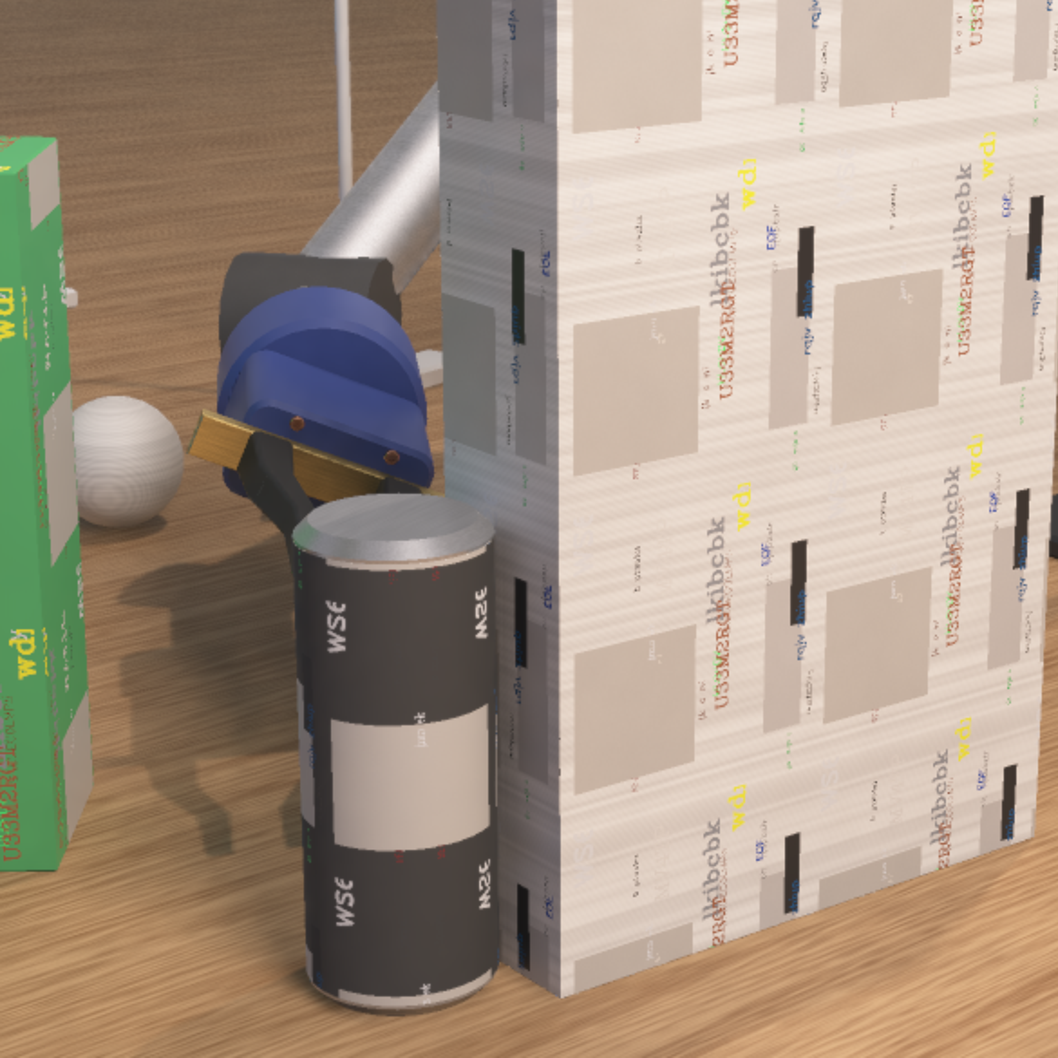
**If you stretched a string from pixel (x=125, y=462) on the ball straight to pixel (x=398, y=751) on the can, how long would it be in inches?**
18.5

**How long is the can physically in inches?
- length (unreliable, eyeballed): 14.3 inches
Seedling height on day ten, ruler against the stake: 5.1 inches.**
5.5

